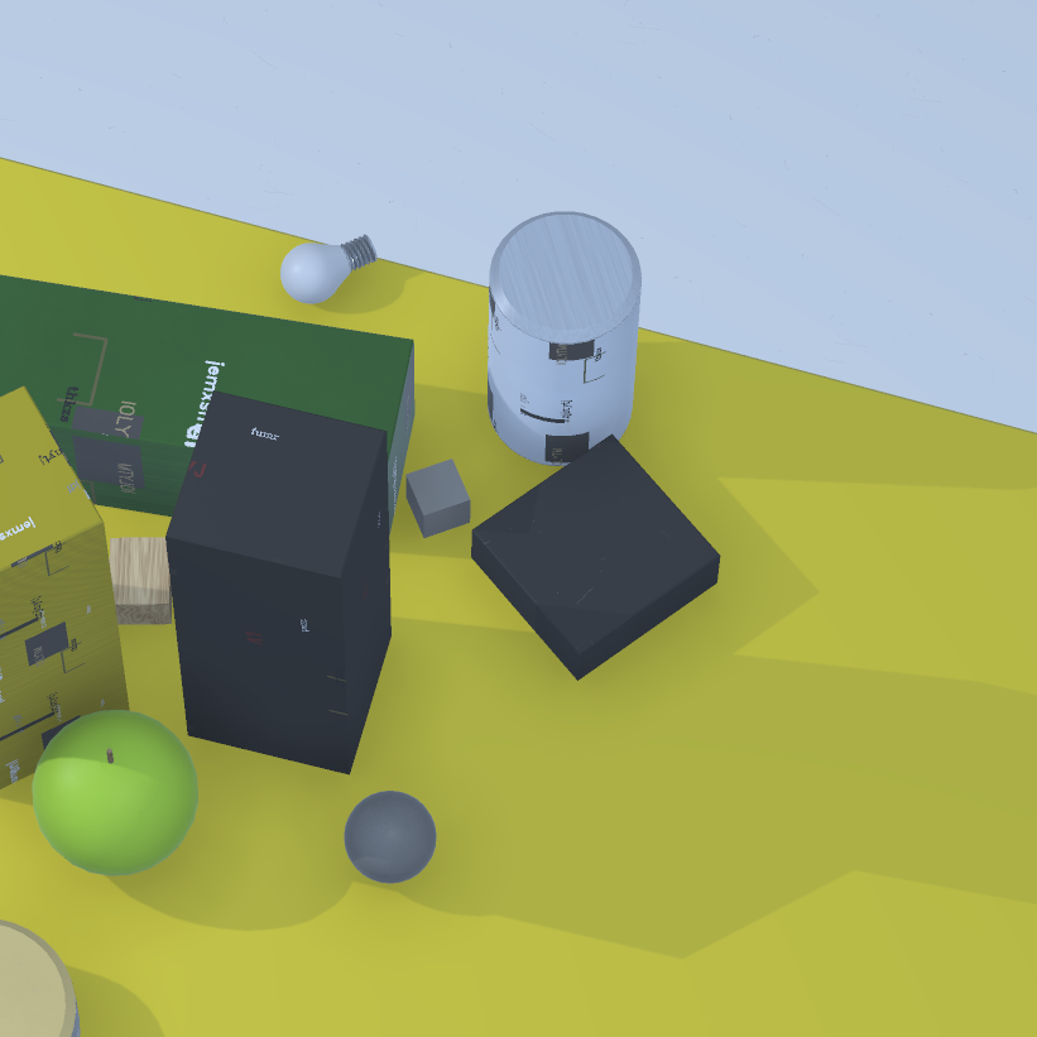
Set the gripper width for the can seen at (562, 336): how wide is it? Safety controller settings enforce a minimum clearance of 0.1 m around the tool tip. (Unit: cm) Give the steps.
Distance ≈ 210.4 cm
Edge pixels: (489, 337), (637, 339)
Size in pixels = √((637 - 489)² + (339 - 337)²) = 148 px
Focal length ≈ 4820 px
Actual size = distance · size in pixels / focal length = 210.4 · 148 / 4820 = 6.5 cm
